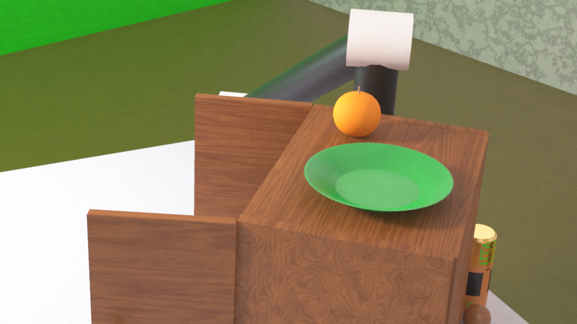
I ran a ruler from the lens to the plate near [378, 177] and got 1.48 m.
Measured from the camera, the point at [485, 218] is 3.82 m away.
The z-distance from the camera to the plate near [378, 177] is 1.48 m.
